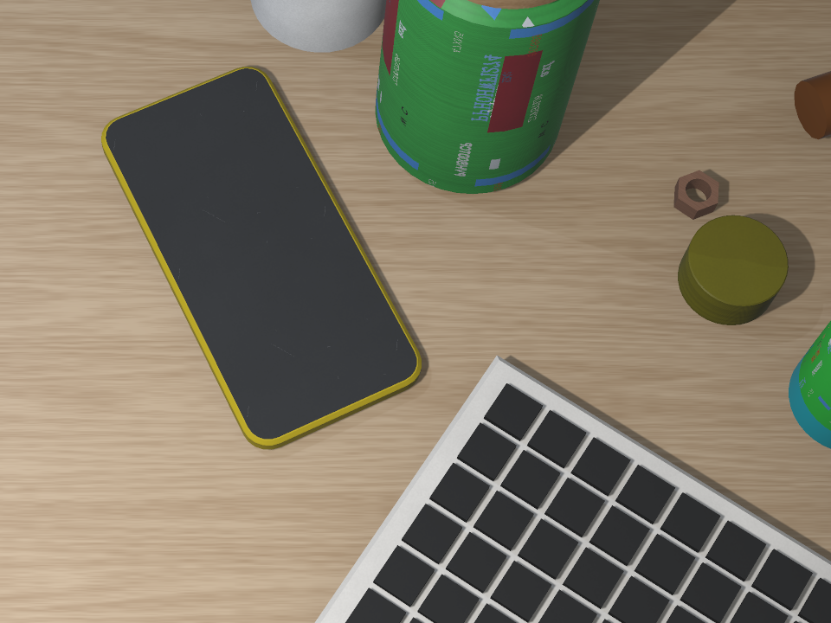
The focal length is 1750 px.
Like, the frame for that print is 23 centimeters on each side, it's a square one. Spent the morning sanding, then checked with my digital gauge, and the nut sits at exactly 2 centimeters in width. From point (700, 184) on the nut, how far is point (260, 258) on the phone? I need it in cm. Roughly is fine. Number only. 20
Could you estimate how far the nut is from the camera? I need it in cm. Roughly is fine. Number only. 78
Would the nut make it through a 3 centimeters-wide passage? yes
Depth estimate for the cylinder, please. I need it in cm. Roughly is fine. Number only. 74
